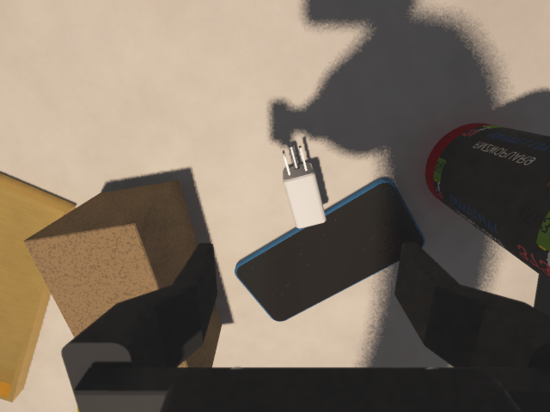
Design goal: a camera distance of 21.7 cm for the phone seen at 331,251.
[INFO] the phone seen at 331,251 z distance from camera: 27.8 cm.
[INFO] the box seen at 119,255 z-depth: 19 cm.
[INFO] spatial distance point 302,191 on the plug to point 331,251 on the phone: 7.6 cm.
